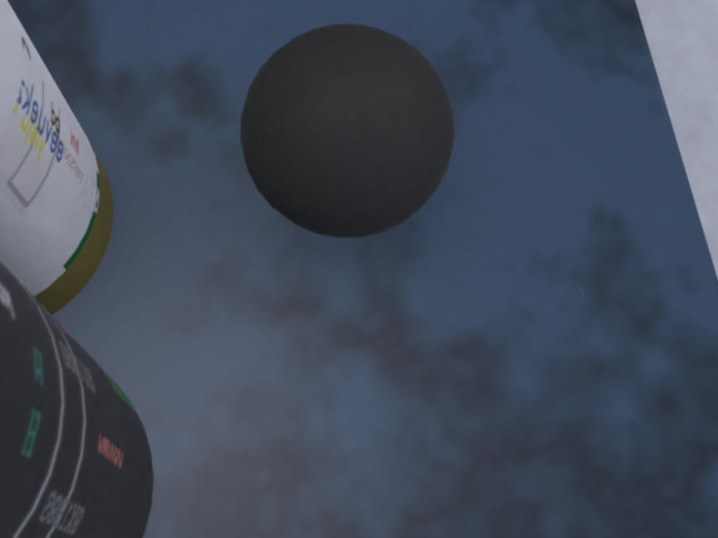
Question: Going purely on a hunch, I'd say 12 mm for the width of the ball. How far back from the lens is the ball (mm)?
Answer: approx. 252 mm

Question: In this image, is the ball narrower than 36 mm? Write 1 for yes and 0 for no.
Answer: 0

